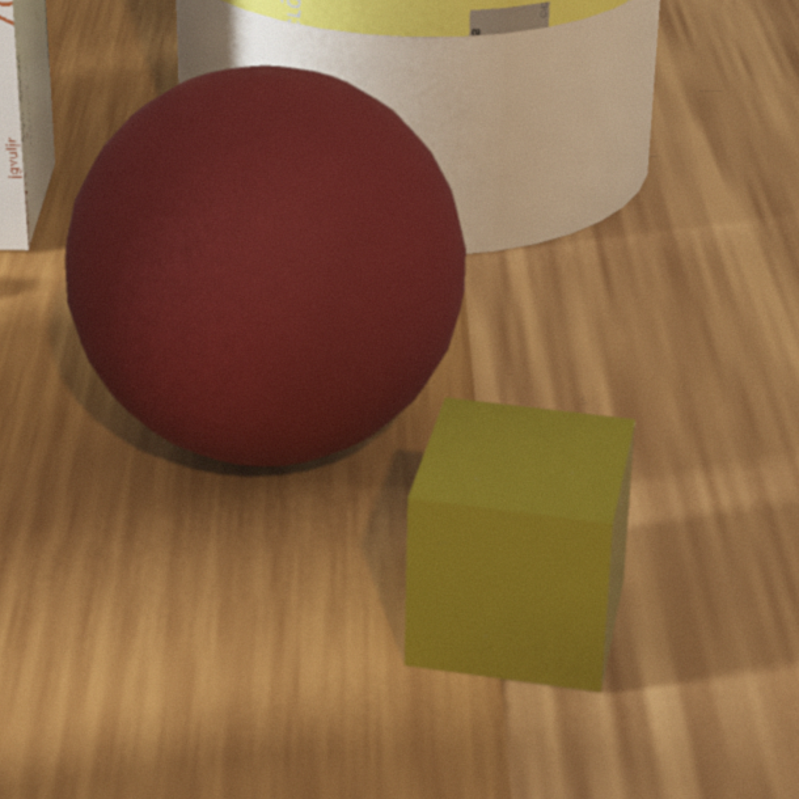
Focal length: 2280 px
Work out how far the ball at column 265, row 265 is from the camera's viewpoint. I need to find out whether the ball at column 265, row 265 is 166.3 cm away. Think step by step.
Actual size ≈ 5.5 cm
Edge pixels: (66, 265), (465, 265)
Size in the image = 465 - 66 = 399 px
Depth = focal length × actual size / size in the image = 2280 × 5.5 / 399 = 31.4 cm
